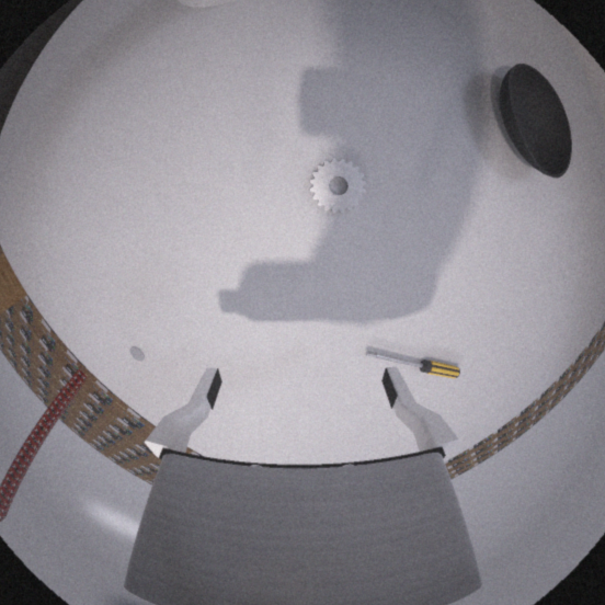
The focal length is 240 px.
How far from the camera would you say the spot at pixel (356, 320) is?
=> 201 millimeters.
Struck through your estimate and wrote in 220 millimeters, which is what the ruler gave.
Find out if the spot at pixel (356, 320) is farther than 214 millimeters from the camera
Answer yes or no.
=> Yes
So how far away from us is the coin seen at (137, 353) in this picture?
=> It's 236 millimeters away.
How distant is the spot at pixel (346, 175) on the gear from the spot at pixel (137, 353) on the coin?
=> It comes to 292 millimeters.
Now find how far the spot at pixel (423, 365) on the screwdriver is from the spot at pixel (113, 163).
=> It comes to 381 millimeters.
